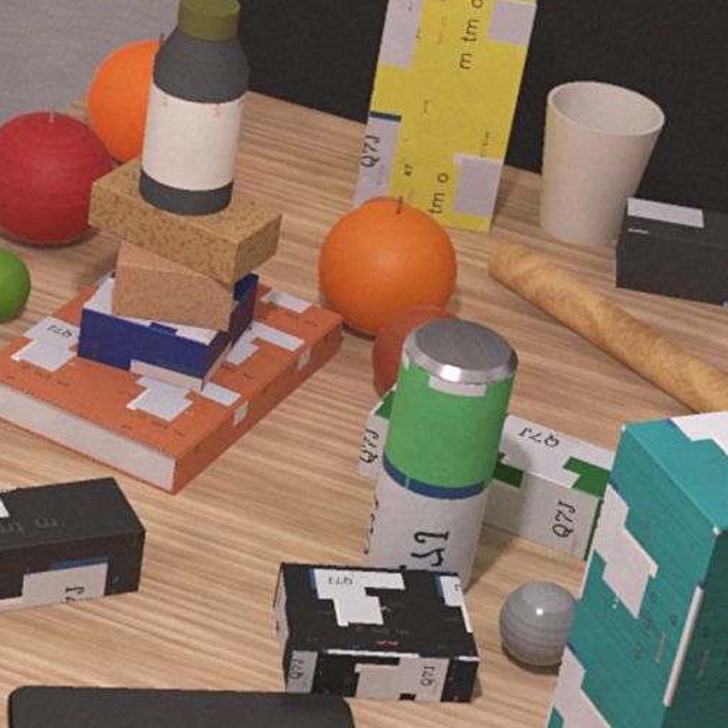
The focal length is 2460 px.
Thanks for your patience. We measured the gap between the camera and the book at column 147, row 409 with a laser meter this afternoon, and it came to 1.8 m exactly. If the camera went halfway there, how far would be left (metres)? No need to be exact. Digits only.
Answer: 0.9
